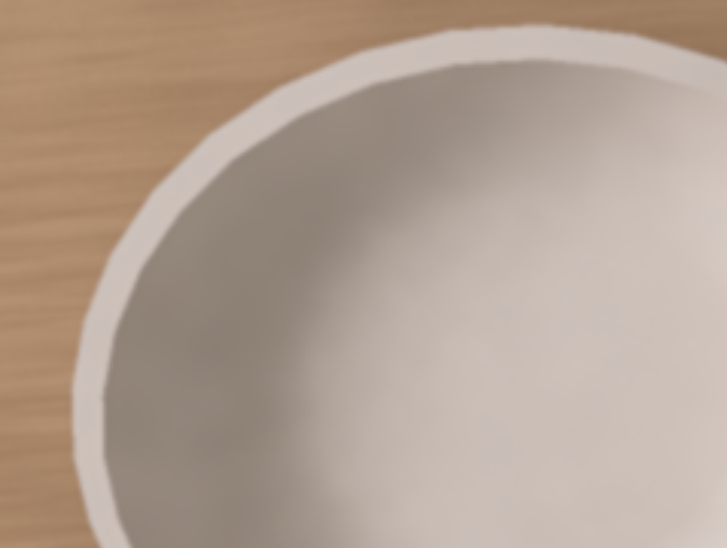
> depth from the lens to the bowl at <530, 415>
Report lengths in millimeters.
147
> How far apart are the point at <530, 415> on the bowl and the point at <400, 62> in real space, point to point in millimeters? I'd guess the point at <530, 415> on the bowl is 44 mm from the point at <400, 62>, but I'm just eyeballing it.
48
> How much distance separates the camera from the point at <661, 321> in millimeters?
140
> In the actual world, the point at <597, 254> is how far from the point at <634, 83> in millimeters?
24
